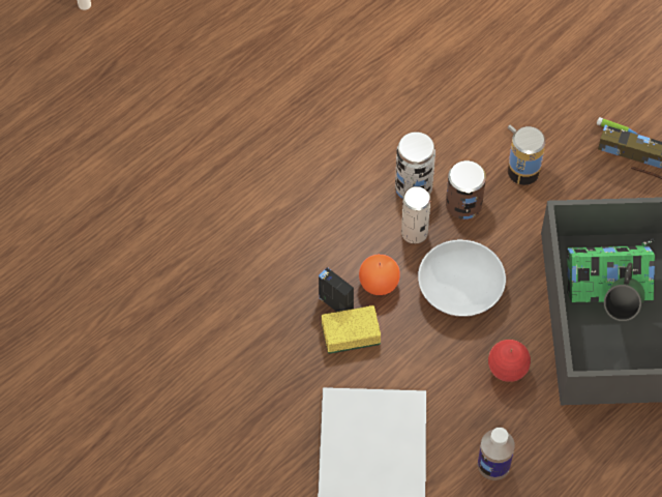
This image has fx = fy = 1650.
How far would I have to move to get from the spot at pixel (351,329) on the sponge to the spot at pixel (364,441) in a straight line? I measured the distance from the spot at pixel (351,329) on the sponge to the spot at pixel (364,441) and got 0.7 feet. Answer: 0.7 feet.
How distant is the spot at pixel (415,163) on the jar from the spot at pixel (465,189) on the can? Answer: 0.3 feet.
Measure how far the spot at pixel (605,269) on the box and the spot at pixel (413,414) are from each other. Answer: 1.4 feet.
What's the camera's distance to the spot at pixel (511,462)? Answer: 9.4 feet.
